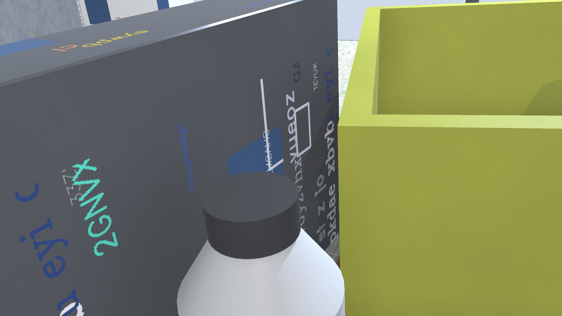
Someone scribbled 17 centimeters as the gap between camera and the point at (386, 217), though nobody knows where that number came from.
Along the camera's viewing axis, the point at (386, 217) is 19.8 centimeters out.
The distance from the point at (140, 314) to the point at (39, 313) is 4.3 centimeters.
